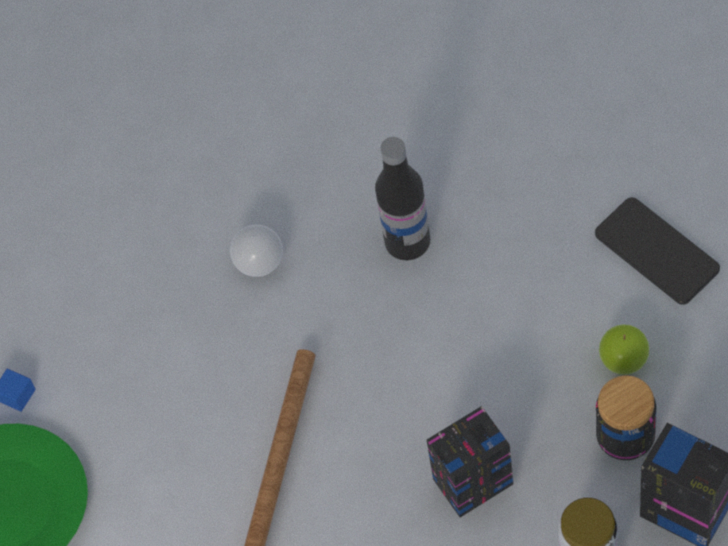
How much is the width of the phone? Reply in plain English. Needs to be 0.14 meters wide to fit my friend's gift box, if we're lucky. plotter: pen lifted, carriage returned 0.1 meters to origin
The phone has a width of 0.07 meters.
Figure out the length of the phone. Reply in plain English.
The overall length of the phone works out to 0.16 meters.
